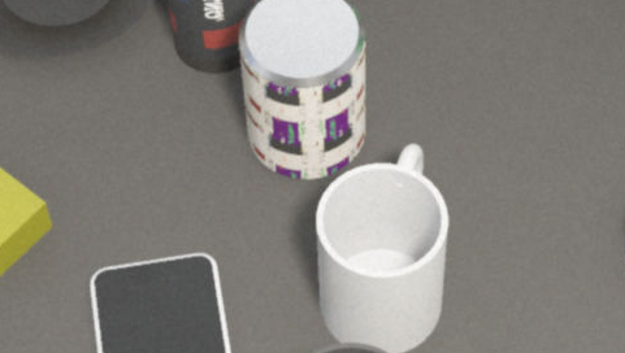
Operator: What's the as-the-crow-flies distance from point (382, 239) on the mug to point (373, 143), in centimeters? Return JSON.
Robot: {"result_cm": 8.1}
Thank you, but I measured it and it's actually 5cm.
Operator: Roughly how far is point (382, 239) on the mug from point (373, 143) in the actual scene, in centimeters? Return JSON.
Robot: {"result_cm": 5}
